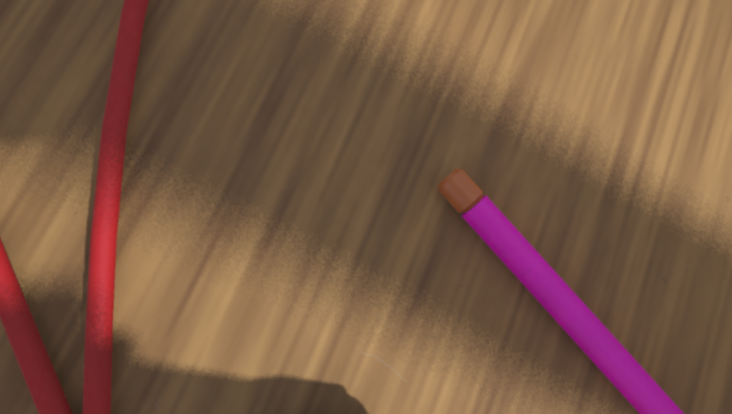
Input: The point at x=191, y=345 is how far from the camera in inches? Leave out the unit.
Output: 4
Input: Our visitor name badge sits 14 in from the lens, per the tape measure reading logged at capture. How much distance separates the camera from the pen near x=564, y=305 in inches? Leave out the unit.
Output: 4
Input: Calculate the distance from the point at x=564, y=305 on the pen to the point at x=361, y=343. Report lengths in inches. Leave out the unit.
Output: 2
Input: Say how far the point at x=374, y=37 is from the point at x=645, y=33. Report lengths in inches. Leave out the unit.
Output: 3
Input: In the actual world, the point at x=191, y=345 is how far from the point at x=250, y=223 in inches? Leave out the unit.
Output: 1
